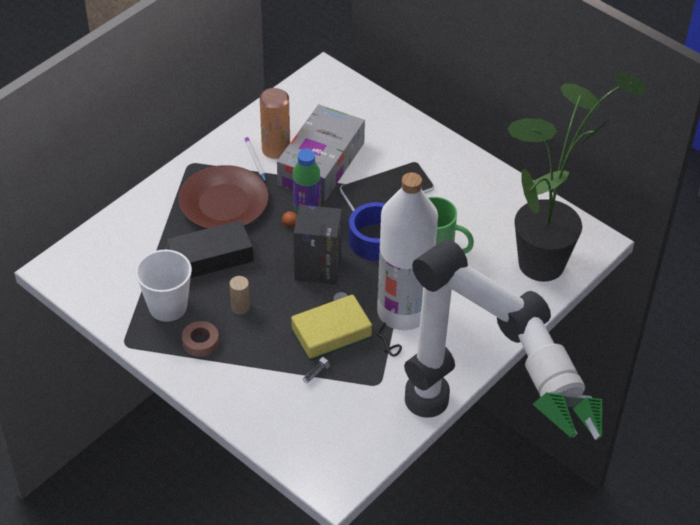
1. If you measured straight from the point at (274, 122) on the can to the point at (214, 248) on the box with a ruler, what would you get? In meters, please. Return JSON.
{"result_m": 0.27}
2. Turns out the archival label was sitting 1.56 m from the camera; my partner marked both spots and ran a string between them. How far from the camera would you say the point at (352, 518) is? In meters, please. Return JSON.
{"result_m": 2.24}
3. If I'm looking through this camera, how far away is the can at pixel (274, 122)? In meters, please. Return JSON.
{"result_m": 2.63}
